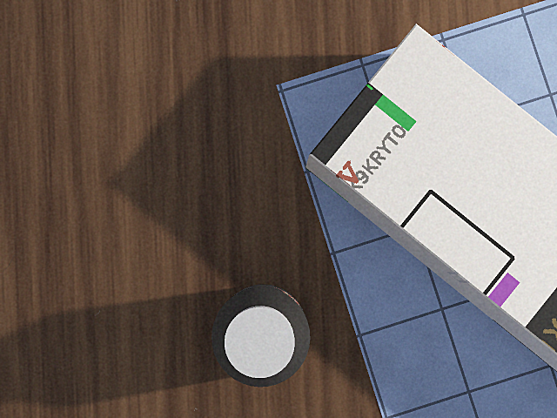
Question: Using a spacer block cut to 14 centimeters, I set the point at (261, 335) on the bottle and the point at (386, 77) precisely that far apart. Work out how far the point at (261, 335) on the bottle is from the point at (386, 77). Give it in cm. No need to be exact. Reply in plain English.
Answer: From what you told me, 14 centimeters.

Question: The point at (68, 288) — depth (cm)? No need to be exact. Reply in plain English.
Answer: That's 53 centimeters.

